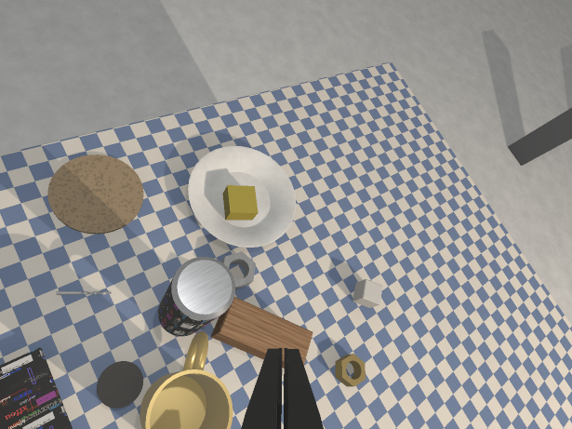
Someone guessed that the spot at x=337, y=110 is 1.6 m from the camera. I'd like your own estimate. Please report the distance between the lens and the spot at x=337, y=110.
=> 0.641 m
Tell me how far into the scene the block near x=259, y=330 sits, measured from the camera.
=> 0.406 m
